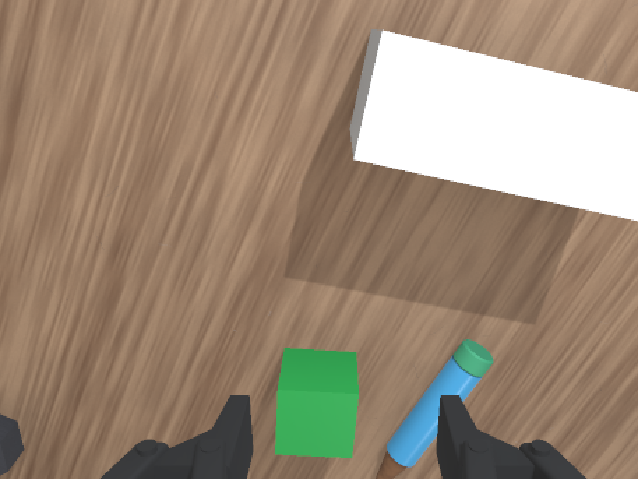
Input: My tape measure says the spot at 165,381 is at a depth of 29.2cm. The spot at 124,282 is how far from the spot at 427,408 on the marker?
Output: 15.7cm
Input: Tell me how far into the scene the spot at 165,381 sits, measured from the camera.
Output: 29.2cm
